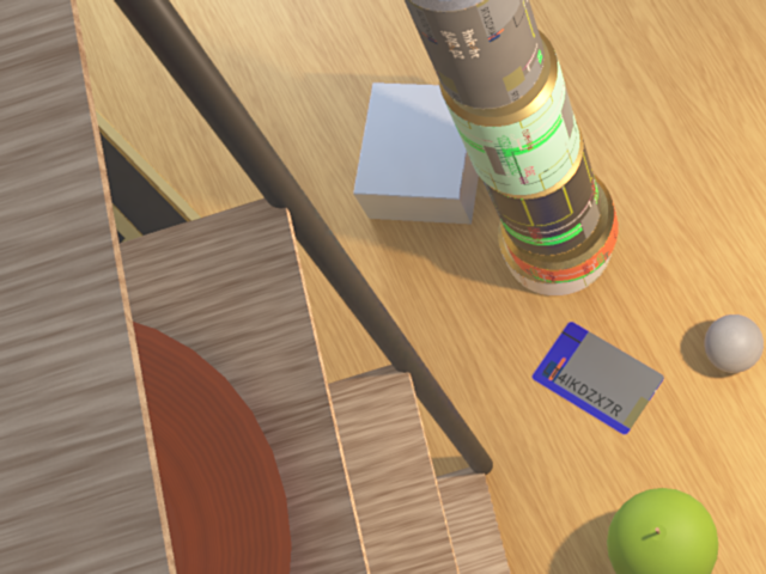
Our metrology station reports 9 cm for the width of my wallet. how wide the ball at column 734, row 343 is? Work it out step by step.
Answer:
Distance: about 114.4 cm
Edge pixels: (705, 343), (763, 343)
Apparent size = 763 - 705 = 58 px
Focal length: about 1590 px
Physical size = distance * apparent size / focal length = 114.4 * 58 / 1590 = 4.2 cm
